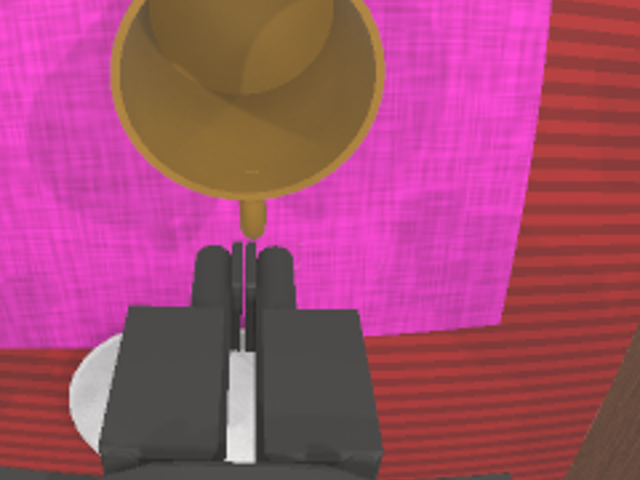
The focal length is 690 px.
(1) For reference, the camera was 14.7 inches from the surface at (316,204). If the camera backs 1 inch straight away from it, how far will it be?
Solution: That would be 15.7 inches.
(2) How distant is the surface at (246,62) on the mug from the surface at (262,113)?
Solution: It comes to 1.2 inches.
